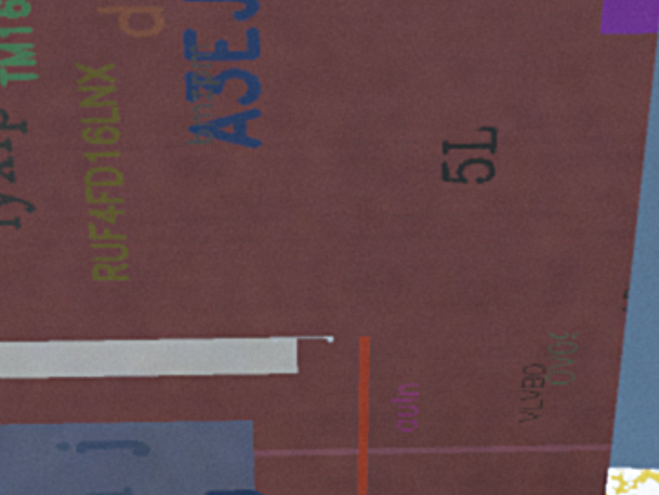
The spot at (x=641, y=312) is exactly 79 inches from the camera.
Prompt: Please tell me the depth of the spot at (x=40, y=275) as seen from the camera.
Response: The camera is 14.9 inches from the spot at (x=40, y=275).

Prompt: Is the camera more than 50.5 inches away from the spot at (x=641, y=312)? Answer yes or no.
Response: yes

